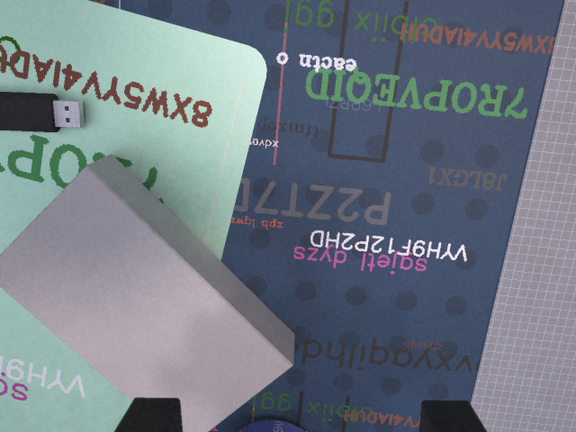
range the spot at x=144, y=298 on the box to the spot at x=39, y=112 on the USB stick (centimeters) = 9.6
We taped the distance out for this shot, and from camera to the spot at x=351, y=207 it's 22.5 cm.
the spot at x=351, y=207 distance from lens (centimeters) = 22.5
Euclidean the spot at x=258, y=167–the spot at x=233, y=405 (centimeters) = 10.7
